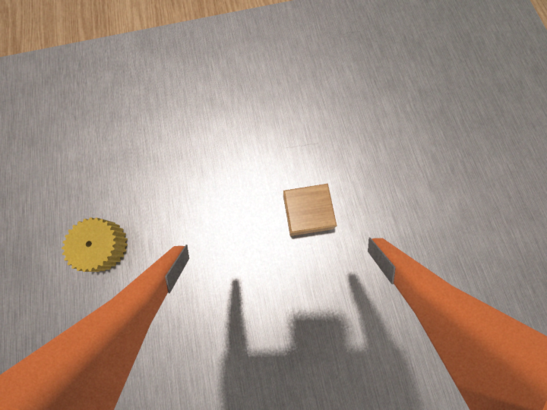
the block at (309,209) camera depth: 9 inches.
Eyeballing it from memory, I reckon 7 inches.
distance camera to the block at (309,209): 9 inches.
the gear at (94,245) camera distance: 9 inches.
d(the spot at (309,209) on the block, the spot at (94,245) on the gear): 8 inches.
